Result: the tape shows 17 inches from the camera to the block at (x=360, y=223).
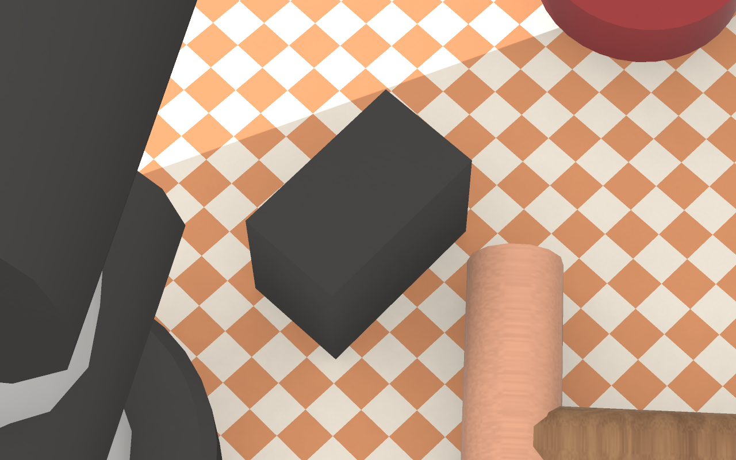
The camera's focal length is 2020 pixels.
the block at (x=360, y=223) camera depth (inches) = 17
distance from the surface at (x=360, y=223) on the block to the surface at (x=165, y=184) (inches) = 2.6
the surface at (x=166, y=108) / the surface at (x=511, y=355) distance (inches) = 4.3
